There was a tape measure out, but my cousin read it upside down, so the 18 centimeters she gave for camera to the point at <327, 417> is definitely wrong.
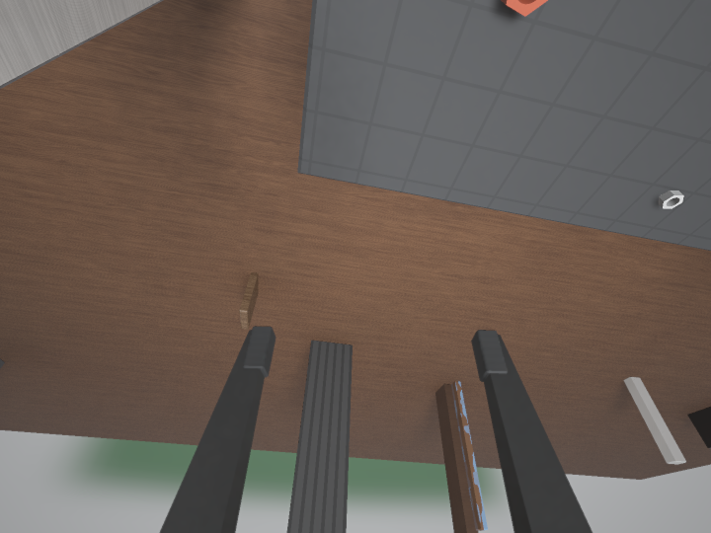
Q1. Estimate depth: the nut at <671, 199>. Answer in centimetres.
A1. 20.1cm

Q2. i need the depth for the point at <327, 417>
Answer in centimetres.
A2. 166.2cm

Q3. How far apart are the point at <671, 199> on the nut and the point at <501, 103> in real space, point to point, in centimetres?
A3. 13cm

